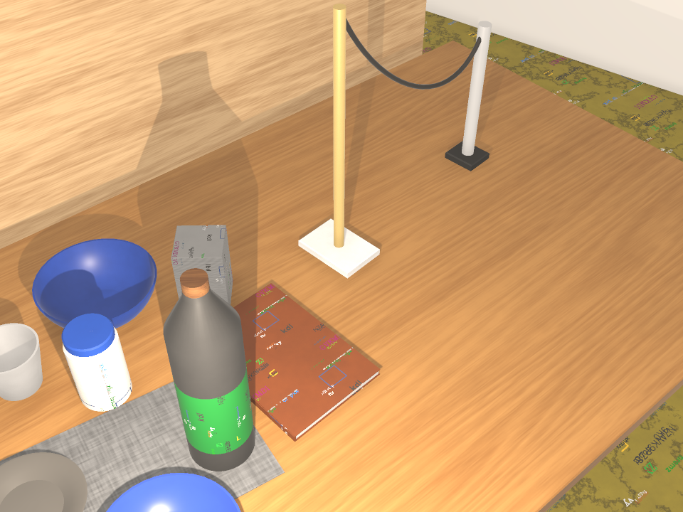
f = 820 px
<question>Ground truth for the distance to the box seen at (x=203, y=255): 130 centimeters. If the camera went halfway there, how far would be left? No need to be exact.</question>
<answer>It works out to 65 centimeters.</answer>
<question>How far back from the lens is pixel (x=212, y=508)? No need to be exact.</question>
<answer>The depth is 110 centimeters.</answer>
